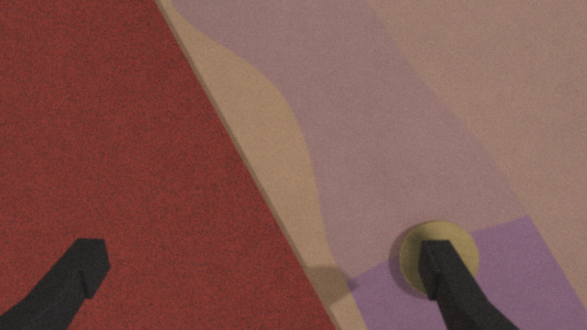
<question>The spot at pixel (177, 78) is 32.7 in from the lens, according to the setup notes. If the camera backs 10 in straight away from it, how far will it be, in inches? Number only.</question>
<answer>42.7</answer>
